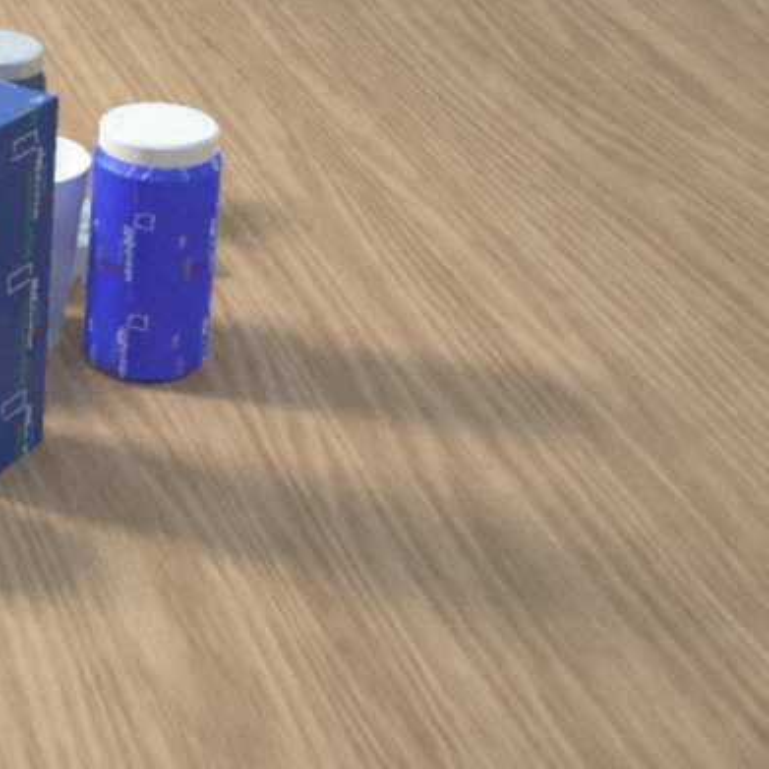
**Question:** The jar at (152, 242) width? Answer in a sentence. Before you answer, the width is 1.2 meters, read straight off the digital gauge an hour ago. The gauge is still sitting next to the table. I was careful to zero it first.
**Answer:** 1.2 meters can't be right. It looks like about 0.07 meters.

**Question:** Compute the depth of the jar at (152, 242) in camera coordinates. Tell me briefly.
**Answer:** Approximately 1.44 meters.

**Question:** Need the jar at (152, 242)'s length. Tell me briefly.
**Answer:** close to 0.16 meters

